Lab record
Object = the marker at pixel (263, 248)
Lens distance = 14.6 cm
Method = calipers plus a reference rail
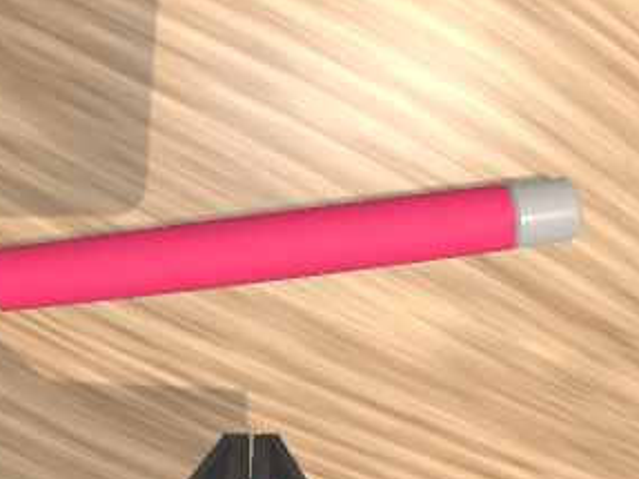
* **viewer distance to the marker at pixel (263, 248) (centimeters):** 14.6
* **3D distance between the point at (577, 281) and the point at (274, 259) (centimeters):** 8.9
